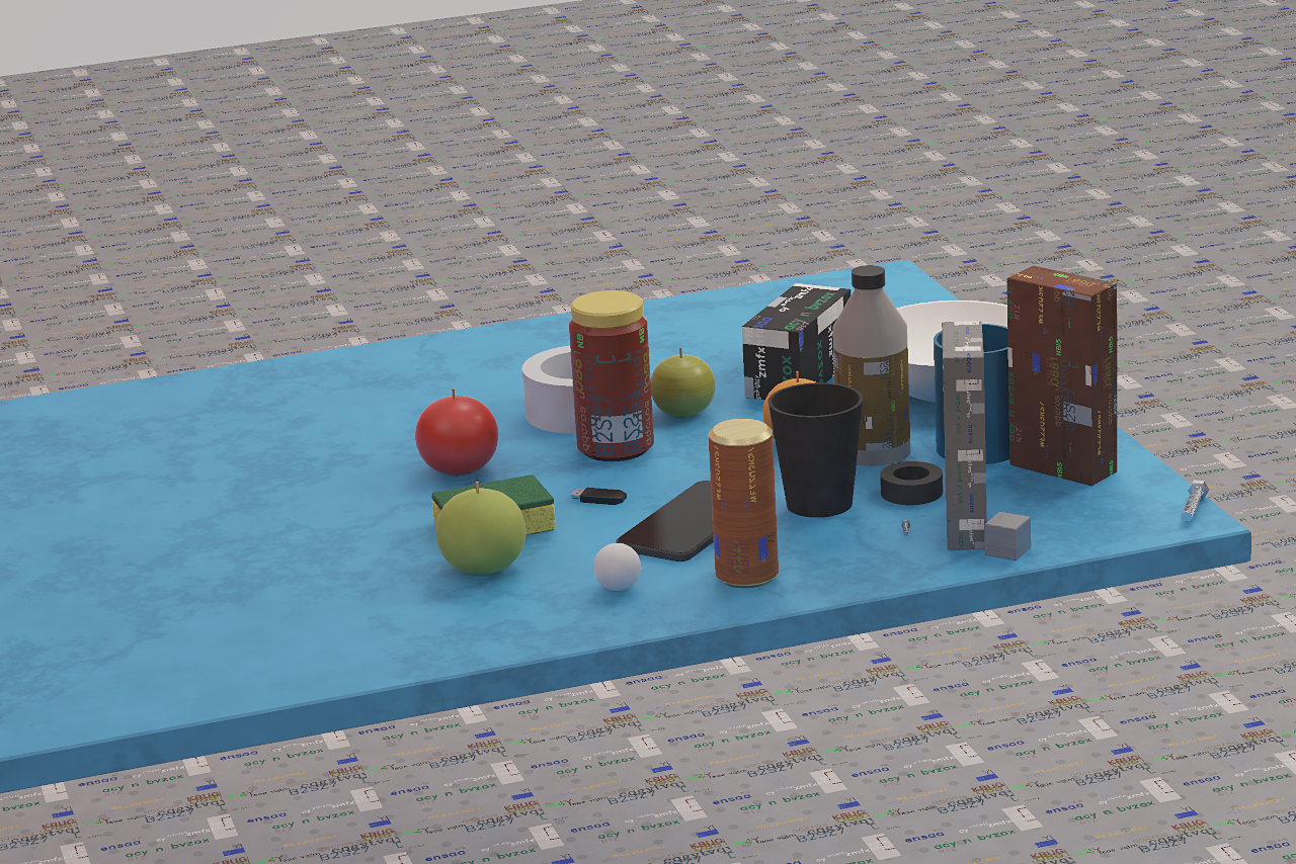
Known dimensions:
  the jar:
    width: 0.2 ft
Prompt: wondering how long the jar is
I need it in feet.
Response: 0.4 ft end to end.

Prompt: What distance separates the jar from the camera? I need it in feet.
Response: Depth: 8.7 ft.

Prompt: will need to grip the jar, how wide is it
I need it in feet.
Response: 0.2 ft wide.

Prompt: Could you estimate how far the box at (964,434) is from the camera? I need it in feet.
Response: That's 8.1 ft.

